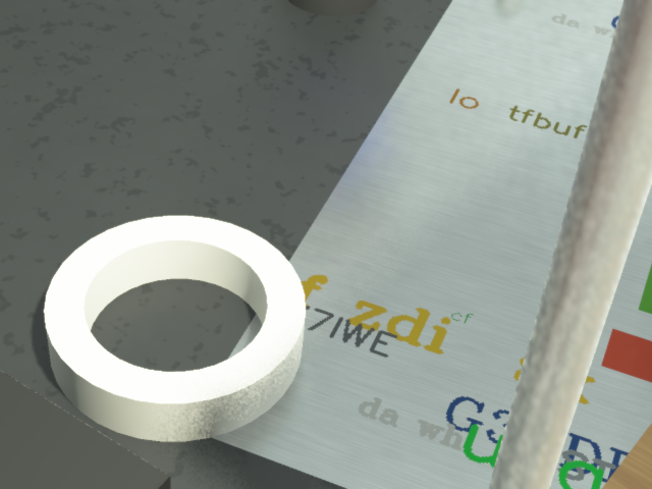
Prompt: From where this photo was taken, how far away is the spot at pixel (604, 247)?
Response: The z-distance from the camera to the spot at pixel (604, 247) is 10.1 in.

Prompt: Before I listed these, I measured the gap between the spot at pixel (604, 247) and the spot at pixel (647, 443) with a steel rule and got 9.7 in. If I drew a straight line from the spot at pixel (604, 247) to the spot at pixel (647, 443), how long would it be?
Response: As the crow flies, the spot at pixel (604, 247) to the spot at pixel (647, 443) is 9.7 in.

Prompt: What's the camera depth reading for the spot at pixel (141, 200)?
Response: The z-distance from the camera to the spot at pixel (141, 200) is 23.1 in.

